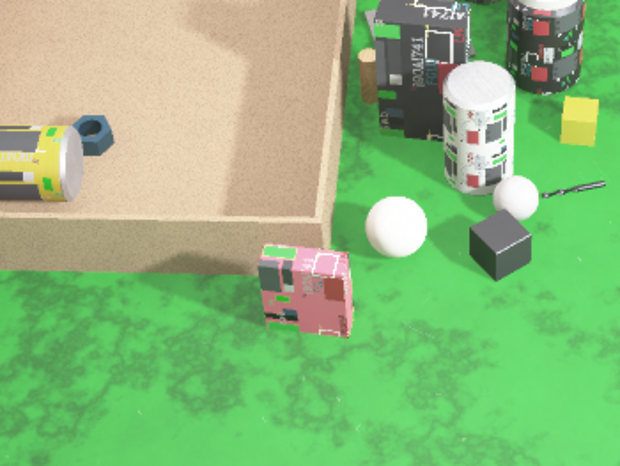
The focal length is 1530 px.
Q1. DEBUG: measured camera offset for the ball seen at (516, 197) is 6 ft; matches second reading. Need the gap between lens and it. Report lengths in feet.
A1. 6 ft

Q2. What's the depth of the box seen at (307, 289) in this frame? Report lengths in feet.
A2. 6 ft

